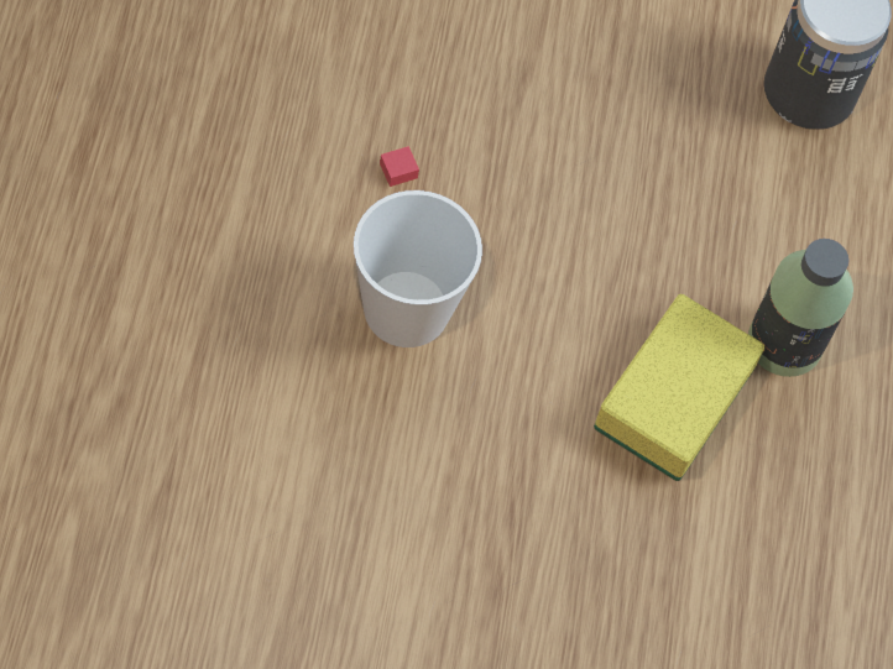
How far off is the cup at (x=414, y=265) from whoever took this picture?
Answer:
about 176 centimetres
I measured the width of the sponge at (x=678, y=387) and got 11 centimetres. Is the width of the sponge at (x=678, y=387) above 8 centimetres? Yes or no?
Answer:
yes
